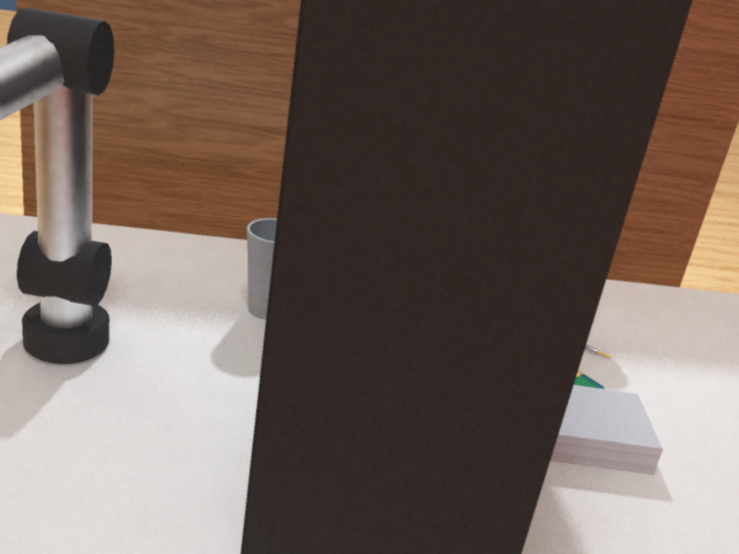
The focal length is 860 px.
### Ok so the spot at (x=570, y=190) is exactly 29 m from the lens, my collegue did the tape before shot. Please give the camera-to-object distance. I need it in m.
It looks closer to 0.48 m, so I'd double-check that 29 m.

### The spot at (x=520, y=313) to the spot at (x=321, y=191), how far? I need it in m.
0.14 m.

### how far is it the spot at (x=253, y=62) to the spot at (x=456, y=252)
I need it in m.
0.948 m.

